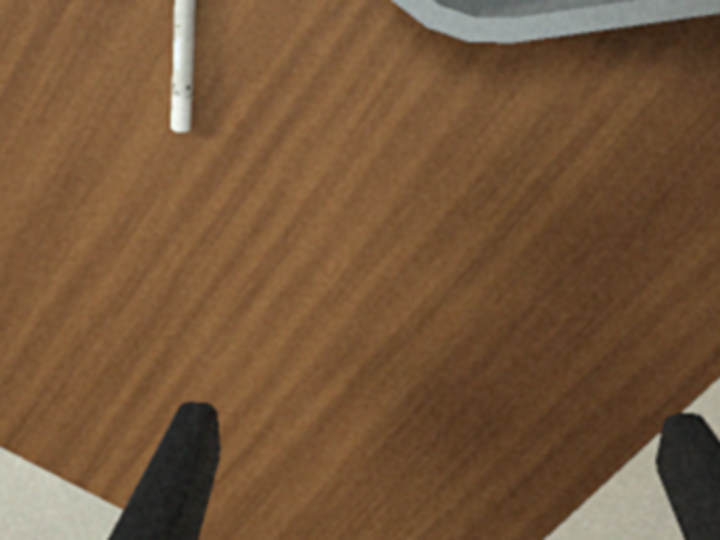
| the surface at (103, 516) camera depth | 1231 mm |
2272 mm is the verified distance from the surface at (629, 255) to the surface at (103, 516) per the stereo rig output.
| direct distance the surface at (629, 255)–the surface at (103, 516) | 2272 mm |
